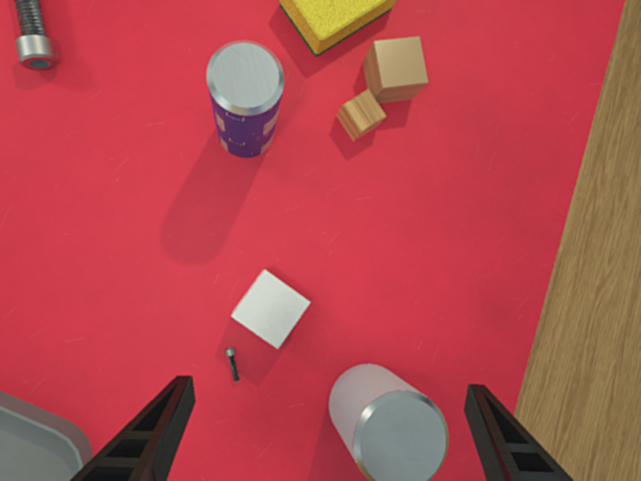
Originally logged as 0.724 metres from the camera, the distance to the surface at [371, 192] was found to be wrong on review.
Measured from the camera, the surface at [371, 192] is 0.47 metres away.
